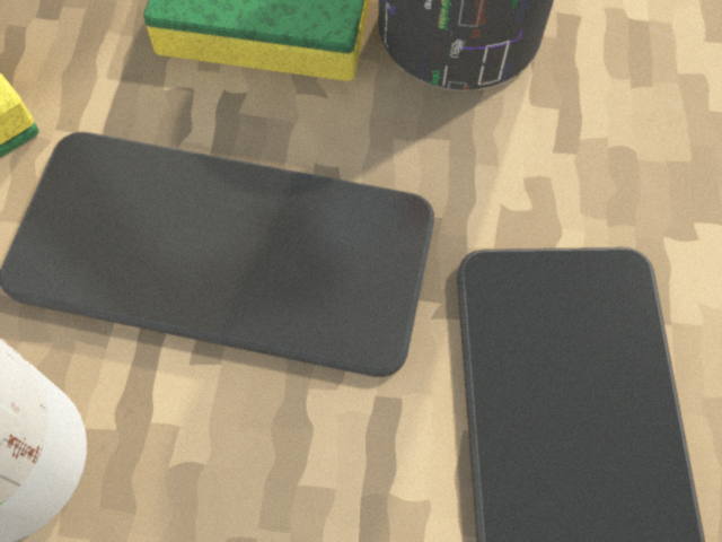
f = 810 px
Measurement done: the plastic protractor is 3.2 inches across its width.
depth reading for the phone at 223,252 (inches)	12.3
